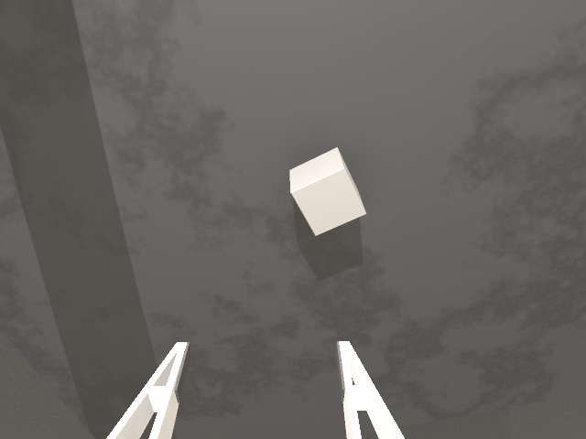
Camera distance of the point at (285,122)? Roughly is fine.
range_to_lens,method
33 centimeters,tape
33 centimeters
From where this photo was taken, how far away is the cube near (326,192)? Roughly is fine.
31 centimeters
